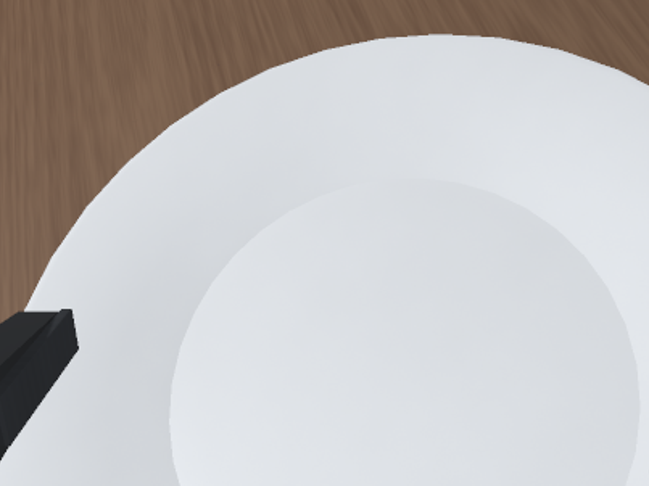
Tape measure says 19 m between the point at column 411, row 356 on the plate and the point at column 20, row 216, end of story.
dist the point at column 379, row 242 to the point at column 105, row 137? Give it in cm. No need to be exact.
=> 14 cm
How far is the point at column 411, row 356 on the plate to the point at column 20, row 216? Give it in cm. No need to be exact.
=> It looks closer to 19 cm, so I'd double-check that 19 m.
